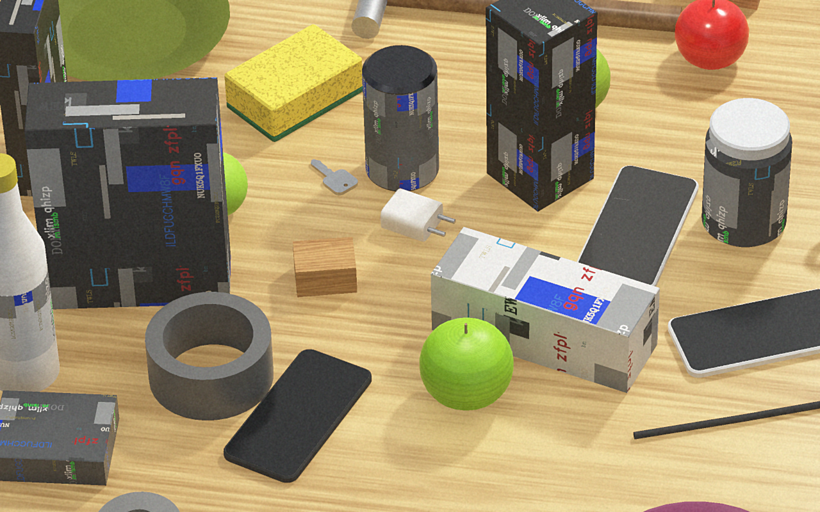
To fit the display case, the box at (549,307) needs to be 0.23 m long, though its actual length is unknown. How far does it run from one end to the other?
0.2 m, roughly.
